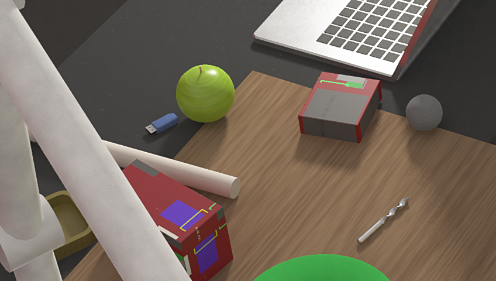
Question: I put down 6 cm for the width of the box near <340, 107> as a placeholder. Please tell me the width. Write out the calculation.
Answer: Depth ≈ 193.1 cm
Edges: (306, 101), (374, 112)
Size in pixels = √((374 - 306)² + (112 - 101)²) = 69 px
Focal length ≈ 1630 px
Actual size = depth · size in pixels / focal length = 193.1 · 69 / 1630 = 8.2 cm
